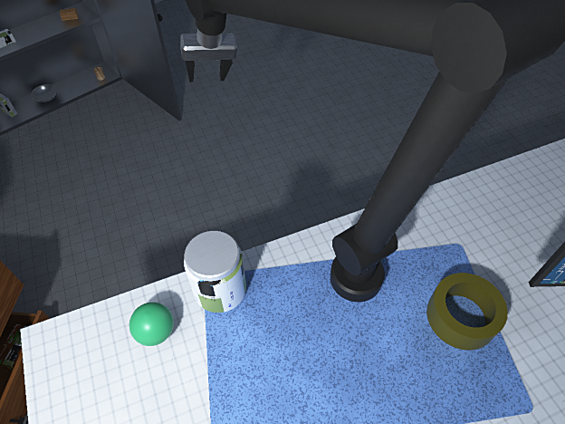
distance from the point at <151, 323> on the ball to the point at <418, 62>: 206.7 cm
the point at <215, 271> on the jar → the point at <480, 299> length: 43.1 cm
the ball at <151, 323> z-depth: 69.3 cm
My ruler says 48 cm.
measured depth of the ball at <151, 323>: 48 cm
